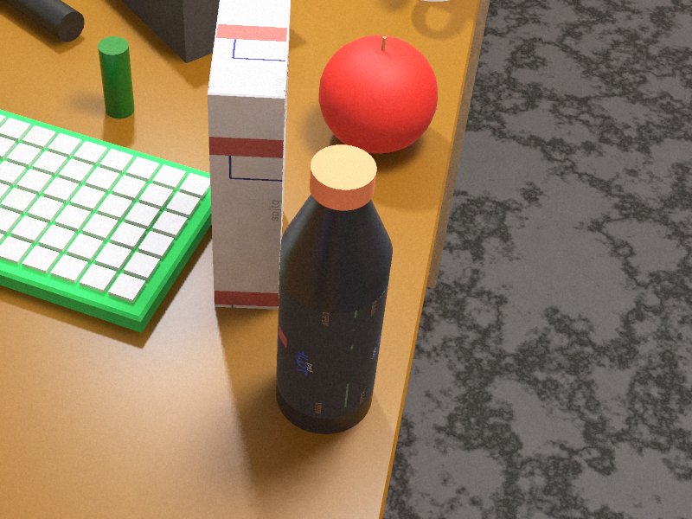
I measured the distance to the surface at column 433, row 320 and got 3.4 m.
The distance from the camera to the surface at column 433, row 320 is 3.4 m.
